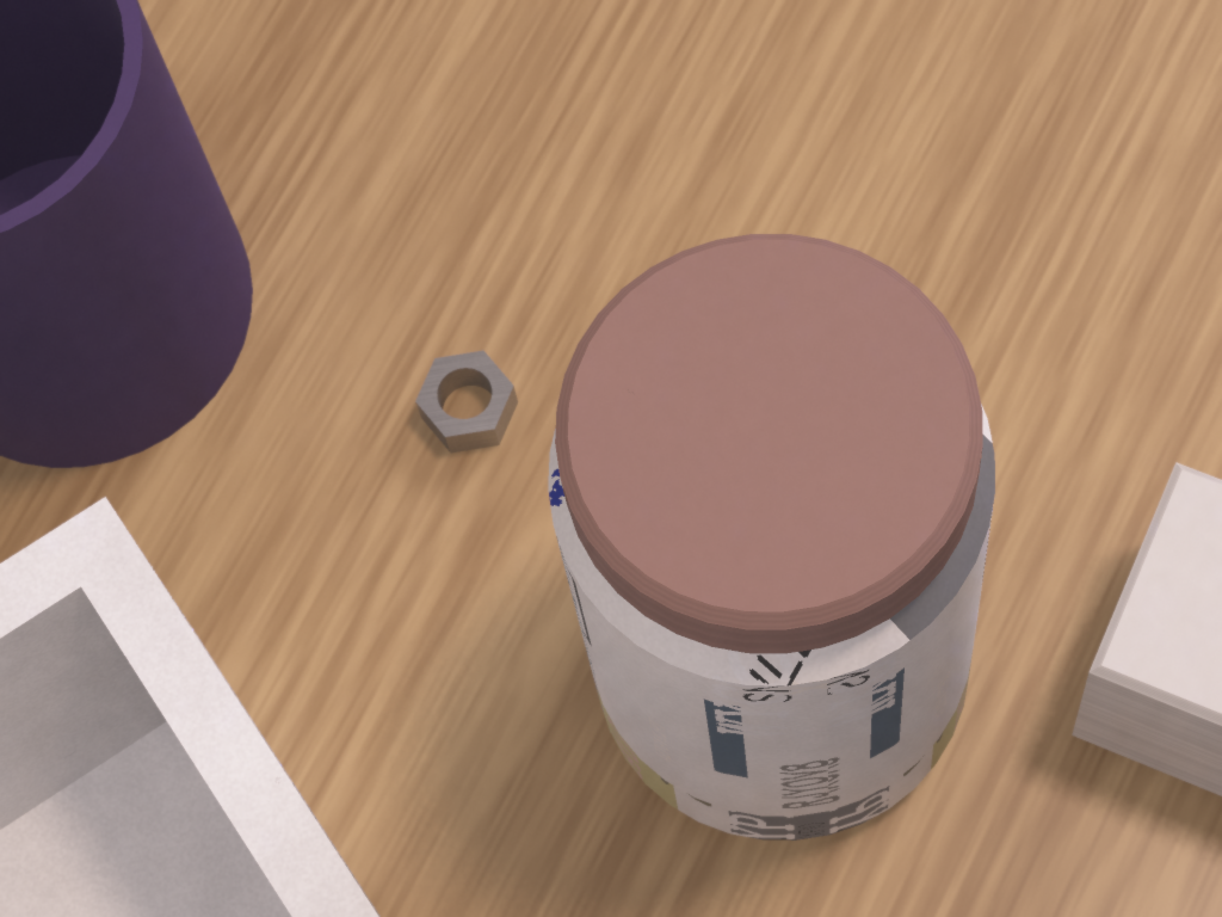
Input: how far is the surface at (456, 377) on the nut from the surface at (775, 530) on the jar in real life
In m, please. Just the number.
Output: 0.148
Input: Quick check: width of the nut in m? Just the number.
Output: 0.018
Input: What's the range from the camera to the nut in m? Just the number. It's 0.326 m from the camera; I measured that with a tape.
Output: 0.326
